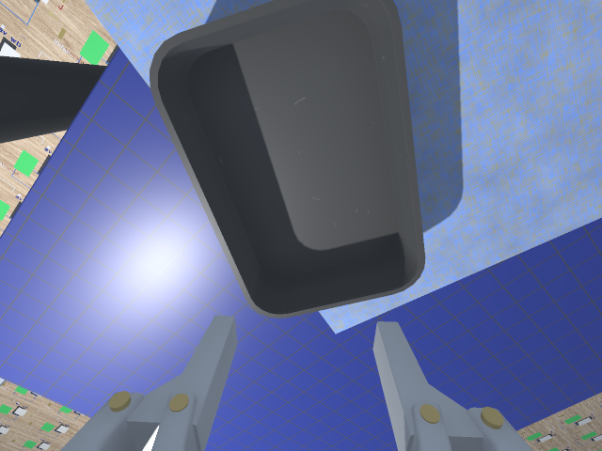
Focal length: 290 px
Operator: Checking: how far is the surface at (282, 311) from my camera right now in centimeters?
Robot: 28.3
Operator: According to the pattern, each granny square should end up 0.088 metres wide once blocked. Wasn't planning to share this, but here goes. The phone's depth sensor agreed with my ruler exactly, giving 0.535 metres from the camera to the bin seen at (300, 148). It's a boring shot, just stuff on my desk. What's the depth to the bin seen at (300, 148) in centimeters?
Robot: 53.5
